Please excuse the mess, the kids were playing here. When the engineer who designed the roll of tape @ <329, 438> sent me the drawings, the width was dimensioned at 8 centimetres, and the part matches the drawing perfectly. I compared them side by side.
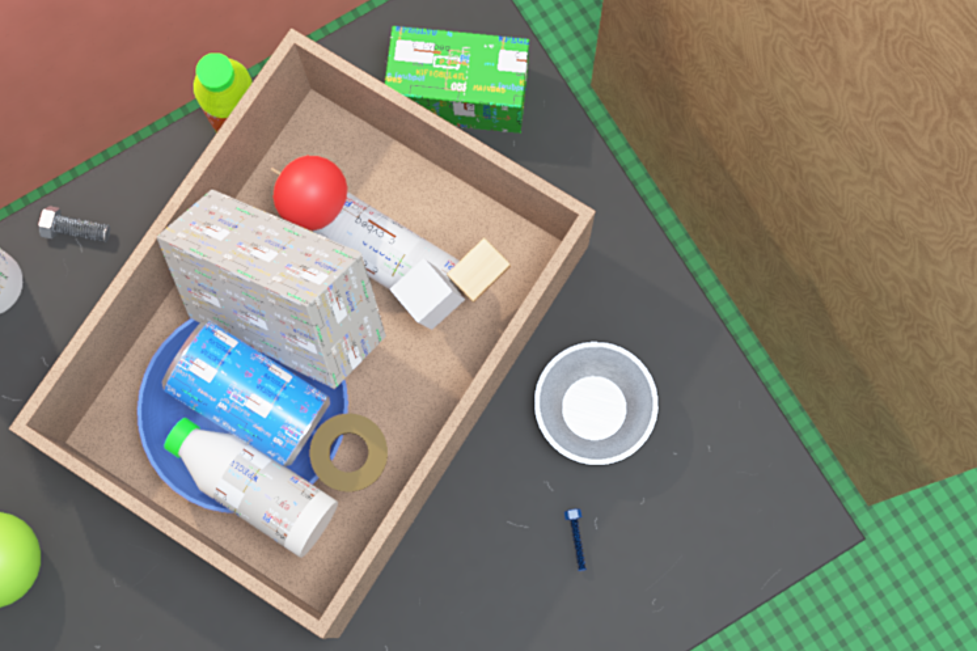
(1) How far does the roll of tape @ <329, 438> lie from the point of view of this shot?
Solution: The roll of tape @ <329, 438> has a depth from the camera of 167 centimetres.
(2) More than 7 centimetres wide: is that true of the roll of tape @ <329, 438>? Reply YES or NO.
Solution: YES.
